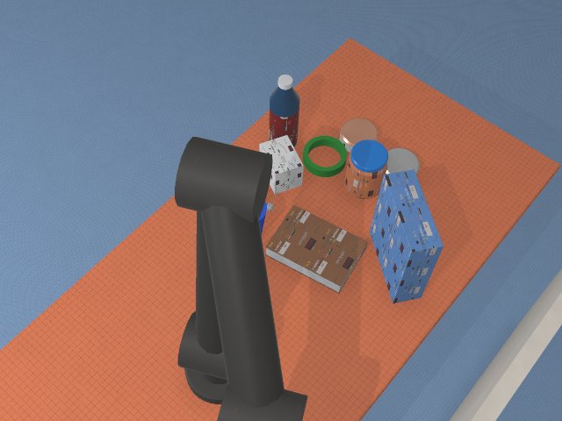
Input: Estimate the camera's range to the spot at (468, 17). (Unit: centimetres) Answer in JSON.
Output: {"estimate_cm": 291}
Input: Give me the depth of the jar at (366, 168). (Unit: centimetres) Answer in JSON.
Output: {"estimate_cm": 147.7}
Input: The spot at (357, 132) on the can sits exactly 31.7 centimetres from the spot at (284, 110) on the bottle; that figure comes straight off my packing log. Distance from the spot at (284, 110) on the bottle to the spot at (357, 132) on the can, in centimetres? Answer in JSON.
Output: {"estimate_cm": 31.7}
